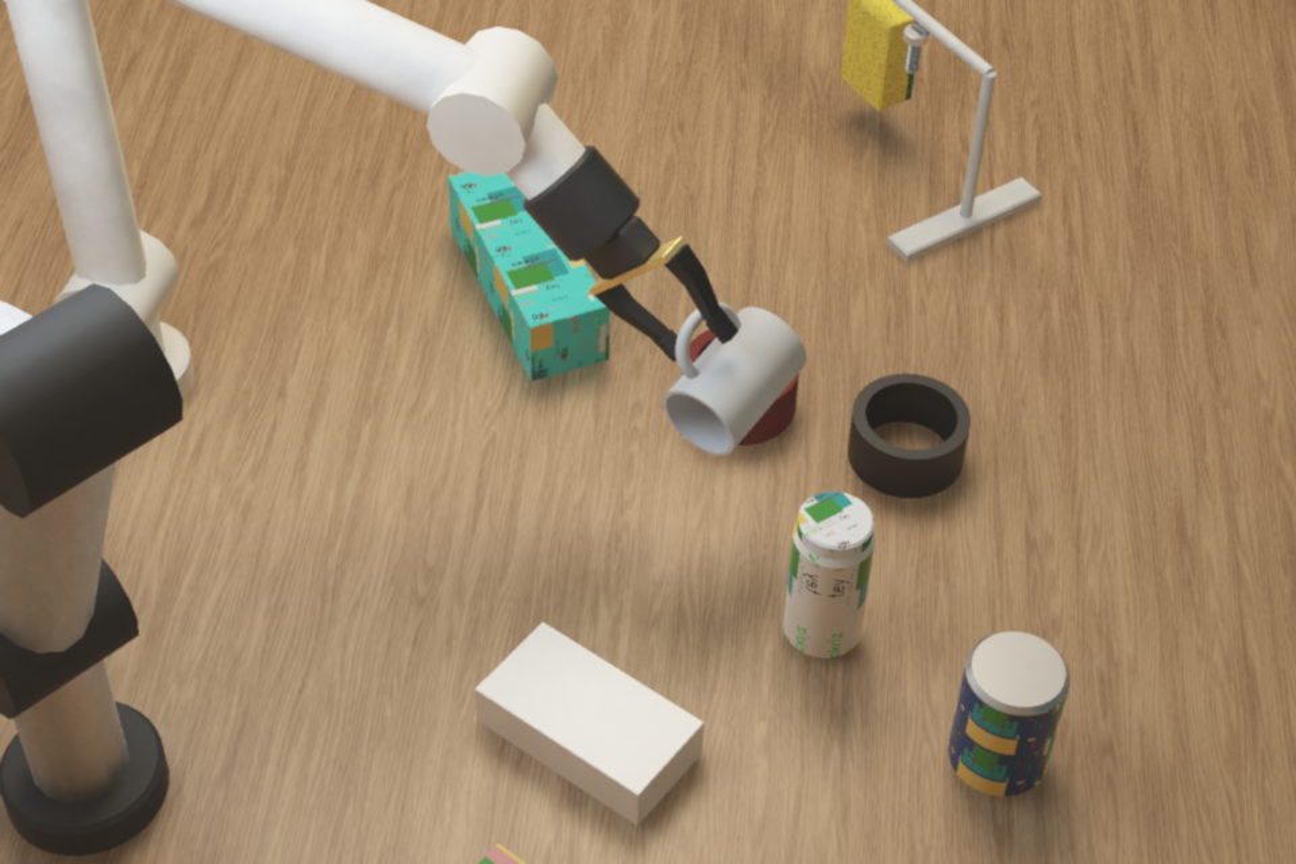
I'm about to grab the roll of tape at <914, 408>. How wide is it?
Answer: 0.09 m
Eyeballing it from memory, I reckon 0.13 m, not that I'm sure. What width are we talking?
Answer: Around 0.09 m, I'd say.
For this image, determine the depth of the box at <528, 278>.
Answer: 1.85 m.
